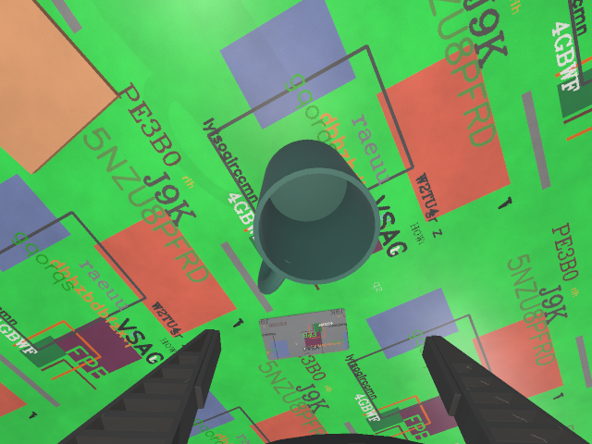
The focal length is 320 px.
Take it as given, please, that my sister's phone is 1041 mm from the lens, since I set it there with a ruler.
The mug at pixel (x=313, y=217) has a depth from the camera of 275 mm.
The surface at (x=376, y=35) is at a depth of 227 mm.
